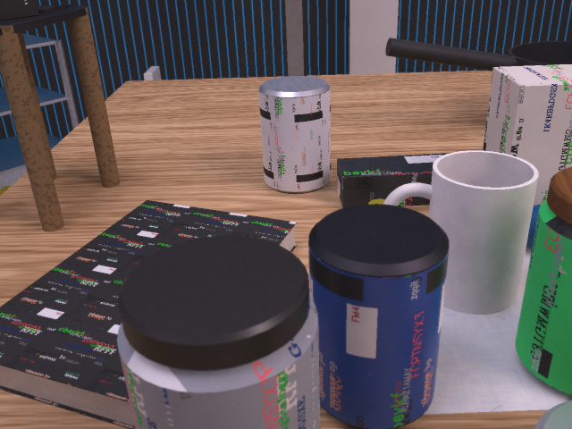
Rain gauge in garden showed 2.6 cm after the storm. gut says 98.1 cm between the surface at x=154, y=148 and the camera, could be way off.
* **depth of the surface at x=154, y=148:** 75 cm.
